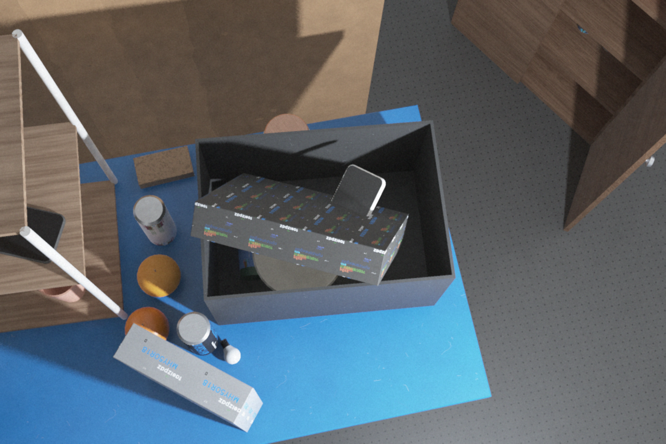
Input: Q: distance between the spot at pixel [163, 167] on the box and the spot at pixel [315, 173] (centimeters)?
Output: 27.5
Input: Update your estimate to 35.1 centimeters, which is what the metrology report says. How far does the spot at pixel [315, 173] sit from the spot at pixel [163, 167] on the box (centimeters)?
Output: 35.1
